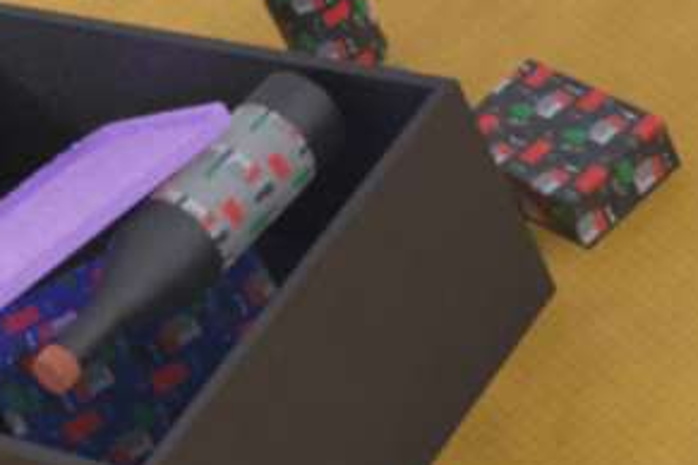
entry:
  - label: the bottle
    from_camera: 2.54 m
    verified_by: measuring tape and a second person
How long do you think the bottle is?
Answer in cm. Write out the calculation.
Distance from the camera: about 254.0 cm, as given
Opposite edges: (40, 381), (325, 96)
Span in pixels = sqrt((325 - 40)^2 + (381 - 96)^2) = 403 px
Focal length: about 3390 px
Real span = distance from the camera * span in pixels / focal length = 254.0 * 403 / 3390 = 30.2 cm
